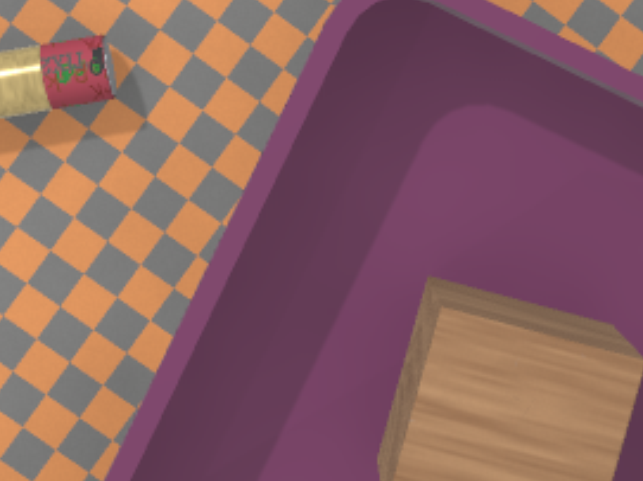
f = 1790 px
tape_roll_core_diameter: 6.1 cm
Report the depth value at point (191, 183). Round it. 40 cm
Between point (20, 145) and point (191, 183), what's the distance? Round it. 4 cm
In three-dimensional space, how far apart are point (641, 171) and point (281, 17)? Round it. 9 cm
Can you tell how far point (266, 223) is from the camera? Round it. 40 cm
